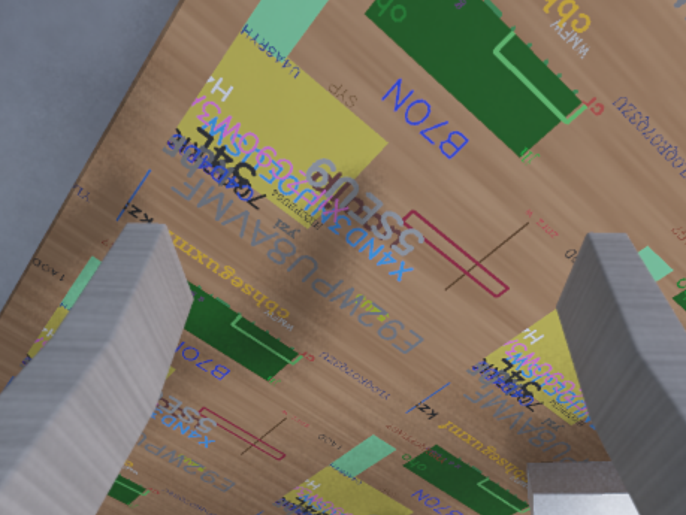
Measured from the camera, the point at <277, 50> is 170 mm away.
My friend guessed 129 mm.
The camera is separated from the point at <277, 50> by 170 mm.
